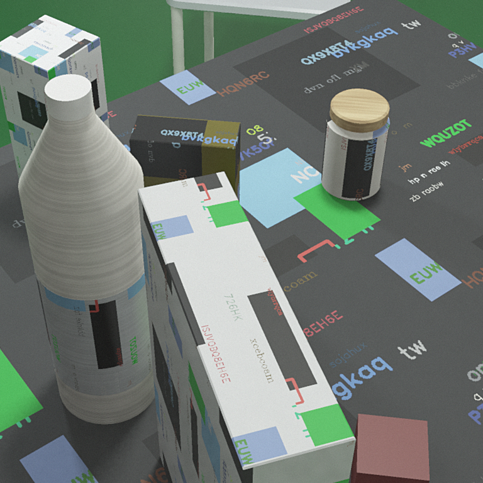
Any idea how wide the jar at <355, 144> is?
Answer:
6.2 cm
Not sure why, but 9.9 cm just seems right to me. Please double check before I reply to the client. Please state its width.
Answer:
6.2 cm
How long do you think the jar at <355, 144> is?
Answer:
11.6 cm
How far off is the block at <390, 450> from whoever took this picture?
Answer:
70.1 cm
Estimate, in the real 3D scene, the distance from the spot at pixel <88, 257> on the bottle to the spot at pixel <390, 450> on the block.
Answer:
27 cm
